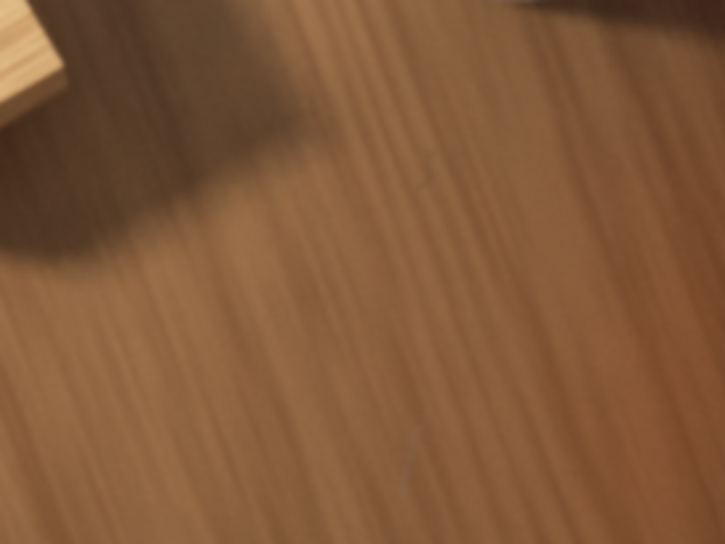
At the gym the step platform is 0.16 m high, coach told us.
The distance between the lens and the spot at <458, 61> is 0.257 m.
